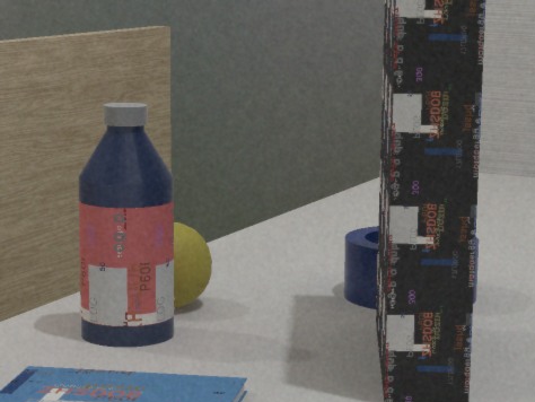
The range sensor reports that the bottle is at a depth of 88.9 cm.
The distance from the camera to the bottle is 88.9 cm.
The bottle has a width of 5.7 cm.
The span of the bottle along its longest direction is 14.9 cm.
